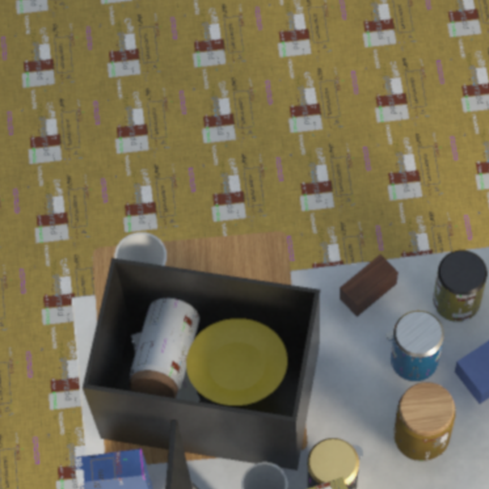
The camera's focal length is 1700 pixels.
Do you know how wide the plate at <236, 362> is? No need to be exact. 14 cm
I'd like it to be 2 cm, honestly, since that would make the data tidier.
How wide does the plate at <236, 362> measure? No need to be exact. 14 cm
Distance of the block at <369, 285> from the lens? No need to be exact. 258 cm
